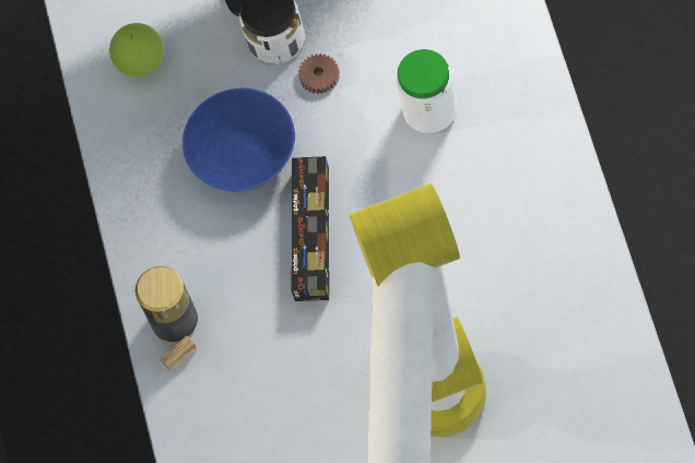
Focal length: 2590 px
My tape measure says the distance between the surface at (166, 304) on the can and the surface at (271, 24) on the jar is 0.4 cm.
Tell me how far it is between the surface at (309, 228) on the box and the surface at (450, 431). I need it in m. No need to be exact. 0.3 m
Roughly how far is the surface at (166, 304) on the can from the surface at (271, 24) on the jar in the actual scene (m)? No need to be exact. Roughly 0.4 m. The 0.4 cm figure must have the wrong number or unit.
